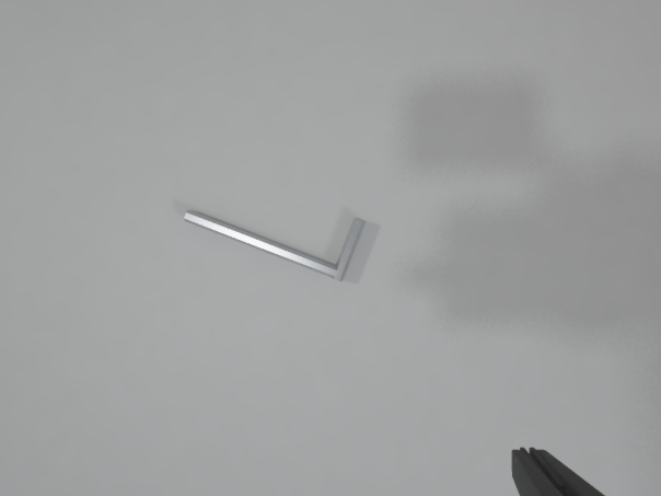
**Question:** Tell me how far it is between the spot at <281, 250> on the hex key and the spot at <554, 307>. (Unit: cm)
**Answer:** 13.1 centimetres

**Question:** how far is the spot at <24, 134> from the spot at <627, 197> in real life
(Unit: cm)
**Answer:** 28.2 centimetres

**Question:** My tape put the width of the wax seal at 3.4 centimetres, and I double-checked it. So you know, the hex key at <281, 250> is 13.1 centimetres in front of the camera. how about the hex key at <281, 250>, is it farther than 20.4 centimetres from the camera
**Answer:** no

